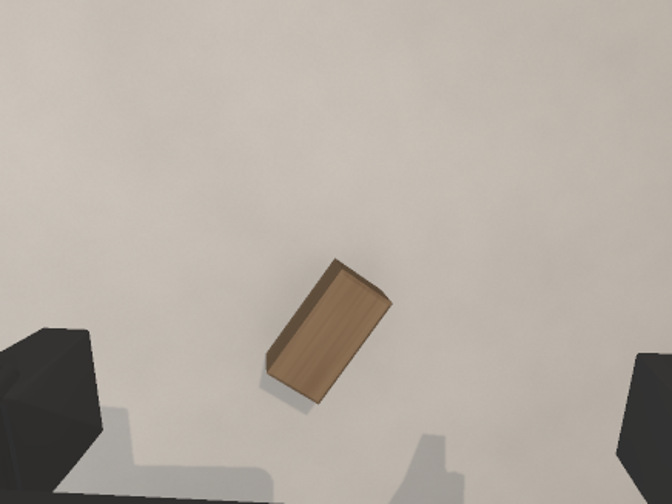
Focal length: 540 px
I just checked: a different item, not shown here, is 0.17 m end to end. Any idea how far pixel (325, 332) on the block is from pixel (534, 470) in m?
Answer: 0.116
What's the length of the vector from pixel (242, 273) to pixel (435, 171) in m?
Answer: 0.077
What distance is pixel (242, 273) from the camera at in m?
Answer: 0.187
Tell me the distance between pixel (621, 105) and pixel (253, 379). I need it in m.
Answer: 0.168
